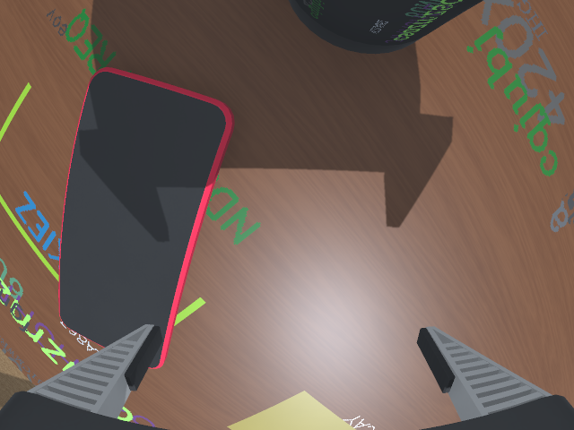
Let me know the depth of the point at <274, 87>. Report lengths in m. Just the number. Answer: 0.117
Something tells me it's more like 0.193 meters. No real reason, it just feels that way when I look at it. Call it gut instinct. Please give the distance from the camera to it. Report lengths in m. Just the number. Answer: 0.117
